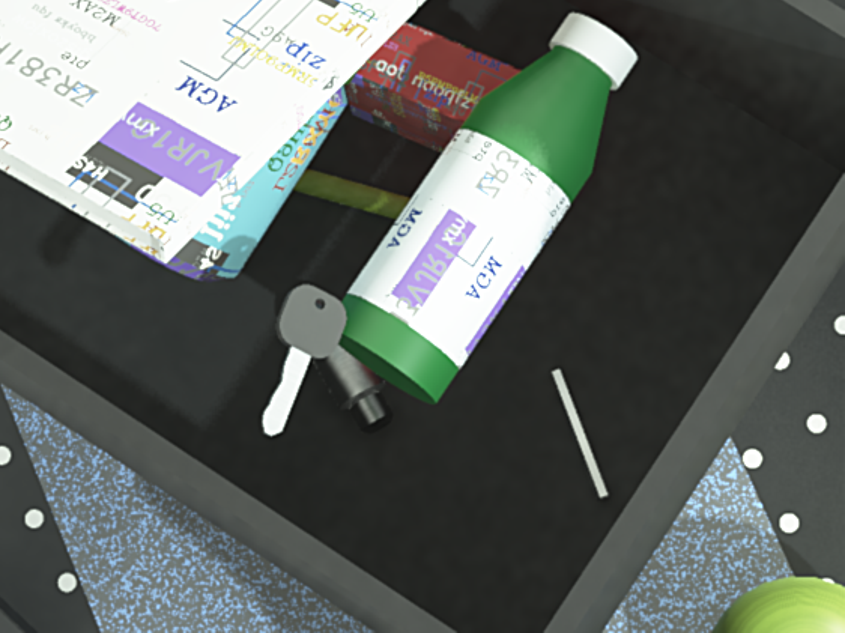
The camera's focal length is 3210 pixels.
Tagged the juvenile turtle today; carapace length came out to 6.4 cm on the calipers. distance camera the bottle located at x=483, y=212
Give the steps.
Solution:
True size ≈ 15.1 cm
Edges: (375, 372), (607, 28)
Apparent size = √((607 − 375)² + (372 − 28)²) = 415 px
Distance from the camera = focal length × true size ÷ apparent size = 3210 × 15.1 ÷ 415 = 116.8 cm
